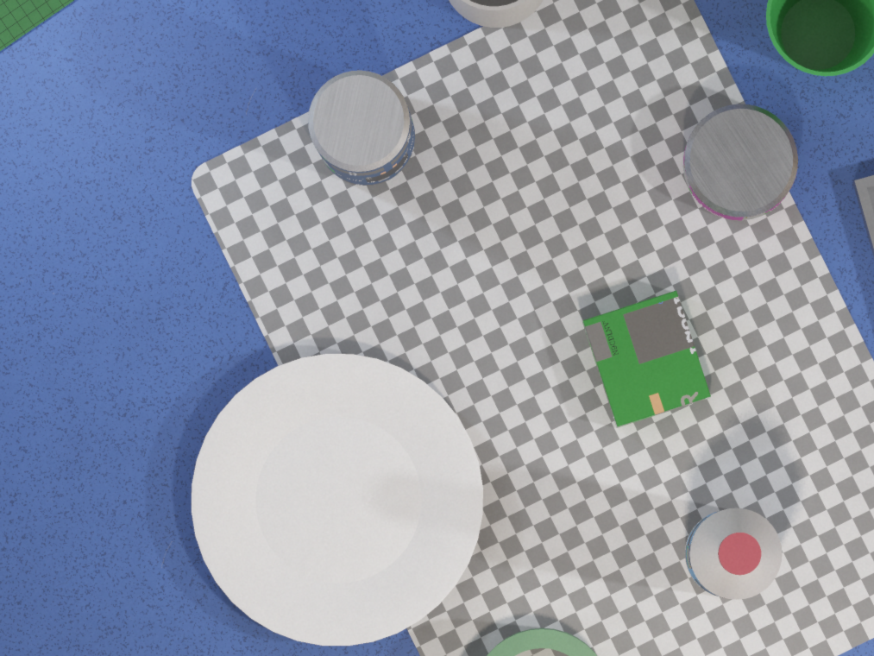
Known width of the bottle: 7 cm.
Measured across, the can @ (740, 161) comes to 9 cm.
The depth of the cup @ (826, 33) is 281 cm.
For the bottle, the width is 7 cm.
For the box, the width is 7 cm.
